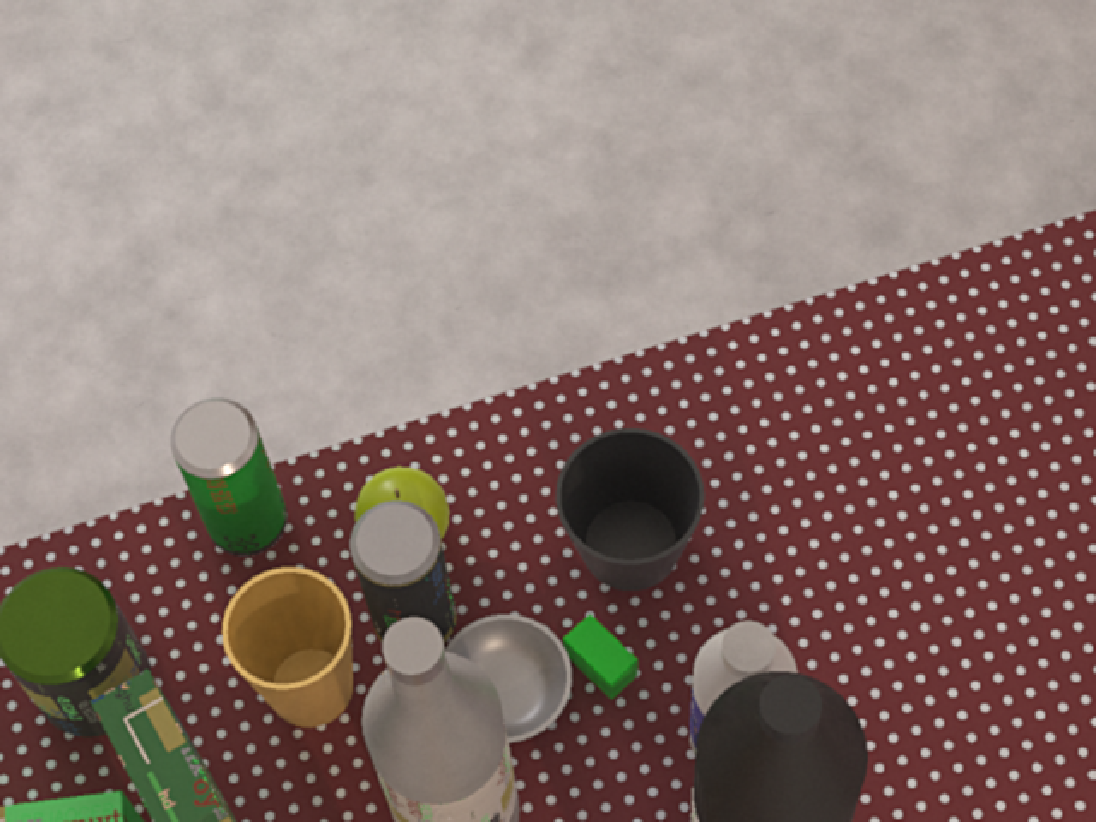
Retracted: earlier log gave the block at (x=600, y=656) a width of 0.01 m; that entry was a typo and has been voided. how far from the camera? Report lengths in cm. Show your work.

Actual size ≈ 2.9 cm
Endpoints: (583, 673), (615, 641)
Apparent size = sqrt((615 - 583)^2 + (673 - 641)^2) = 45 px
Focal length ≈ 2270 px
Distance = focal length * actual size / apparent size = 2270 * 2.9 / 45 = 146.3 cm
